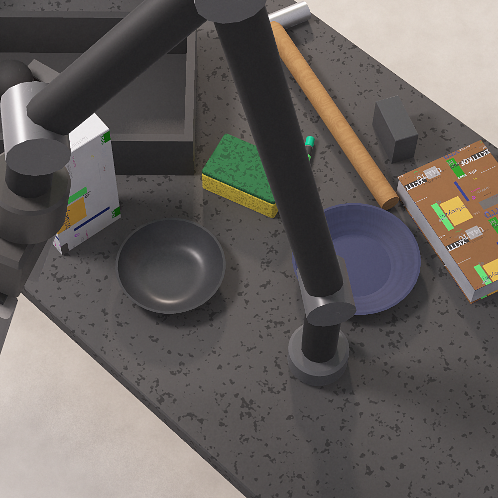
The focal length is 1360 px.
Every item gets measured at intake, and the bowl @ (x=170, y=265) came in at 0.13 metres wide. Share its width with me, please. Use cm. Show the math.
Real size ≈ 13.0 cm (given)
No estimate is needed, so the answer is 13.0 cm.
